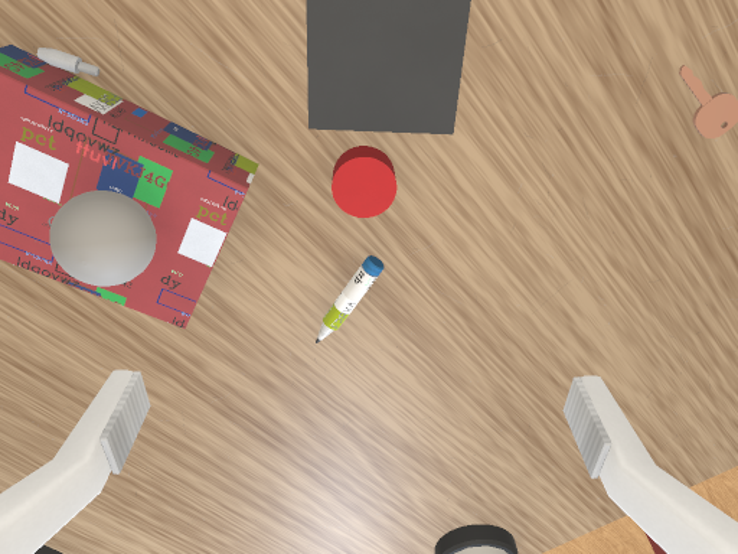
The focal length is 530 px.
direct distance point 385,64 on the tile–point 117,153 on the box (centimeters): 16
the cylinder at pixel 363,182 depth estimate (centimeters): 33
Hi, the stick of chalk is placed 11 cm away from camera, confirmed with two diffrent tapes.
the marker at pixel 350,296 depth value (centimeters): 38
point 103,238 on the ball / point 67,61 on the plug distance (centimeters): 11
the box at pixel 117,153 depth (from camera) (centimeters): 29
